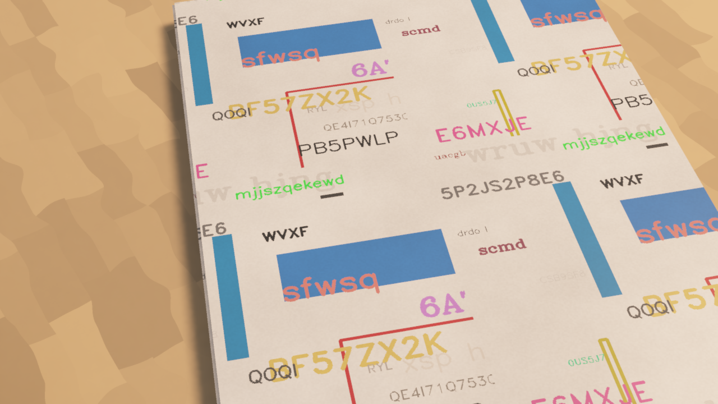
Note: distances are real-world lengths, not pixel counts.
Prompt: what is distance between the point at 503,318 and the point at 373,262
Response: 44 millimetres

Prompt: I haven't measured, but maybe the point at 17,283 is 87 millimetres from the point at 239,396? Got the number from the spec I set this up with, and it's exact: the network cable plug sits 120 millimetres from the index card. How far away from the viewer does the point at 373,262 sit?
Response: 325 millimetres

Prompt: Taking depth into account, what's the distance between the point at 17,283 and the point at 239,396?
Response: 91 millimetres

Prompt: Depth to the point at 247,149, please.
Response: 361 millimetres

